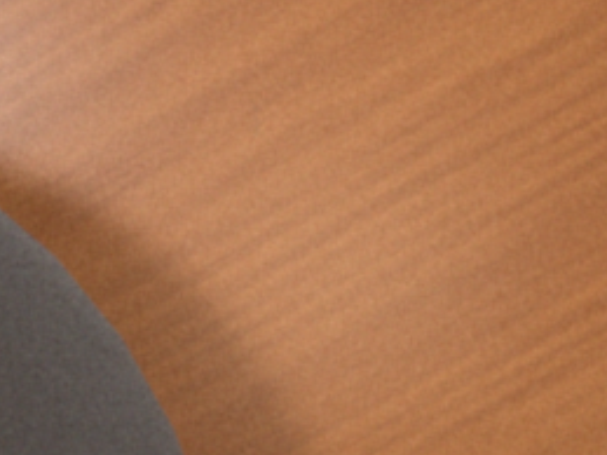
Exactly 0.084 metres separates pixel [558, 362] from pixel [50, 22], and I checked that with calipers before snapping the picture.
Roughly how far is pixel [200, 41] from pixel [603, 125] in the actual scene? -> 0.055 metres
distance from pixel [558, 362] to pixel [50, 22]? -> 0.084 metres
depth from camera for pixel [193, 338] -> 0.121 metres
